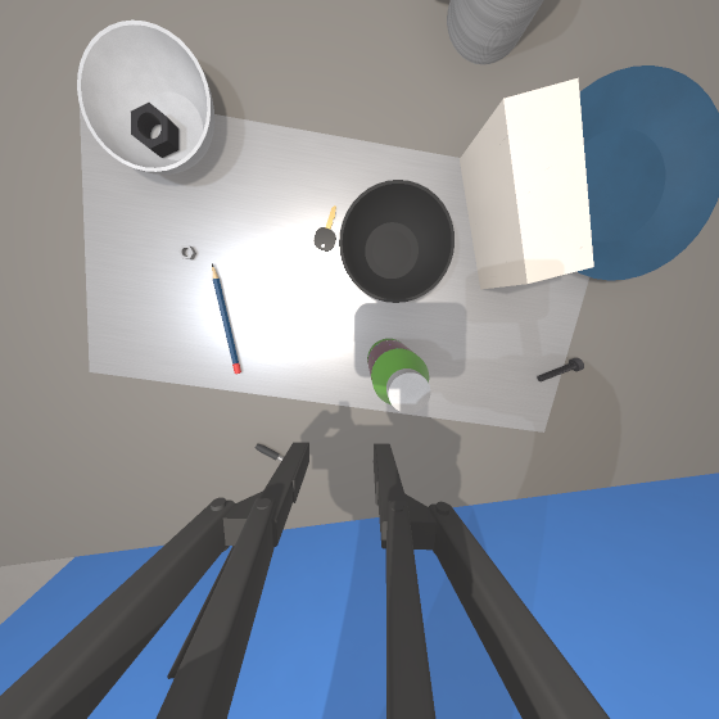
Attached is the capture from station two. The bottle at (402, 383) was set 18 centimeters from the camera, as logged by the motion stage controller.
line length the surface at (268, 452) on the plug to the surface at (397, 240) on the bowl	25.7 centimeters
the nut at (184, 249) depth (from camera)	26.7 centimeters
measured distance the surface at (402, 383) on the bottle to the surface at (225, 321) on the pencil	19.5 centimeters
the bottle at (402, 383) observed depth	18 centimeters
